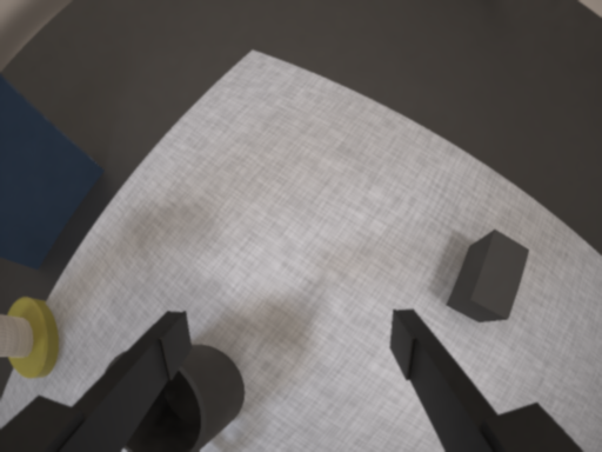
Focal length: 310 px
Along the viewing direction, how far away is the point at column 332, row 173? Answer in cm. 27.3 cm
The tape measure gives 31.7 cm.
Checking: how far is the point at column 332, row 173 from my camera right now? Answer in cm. 31.7 cm
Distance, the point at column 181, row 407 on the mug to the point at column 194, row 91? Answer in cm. 193.4 cm
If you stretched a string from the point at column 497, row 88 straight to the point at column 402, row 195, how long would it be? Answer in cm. 200 cm
